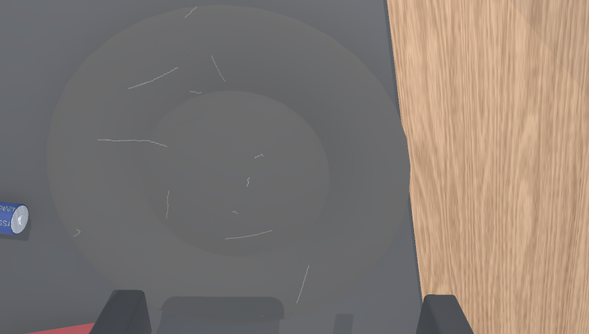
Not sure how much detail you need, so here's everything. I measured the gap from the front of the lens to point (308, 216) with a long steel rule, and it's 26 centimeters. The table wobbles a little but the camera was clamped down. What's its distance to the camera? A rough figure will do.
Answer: 26 centimeters
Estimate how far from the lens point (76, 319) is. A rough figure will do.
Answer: roughly 30 centimeters
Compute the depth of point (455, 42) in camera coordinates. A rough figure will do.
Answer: roughly 145 centimeters
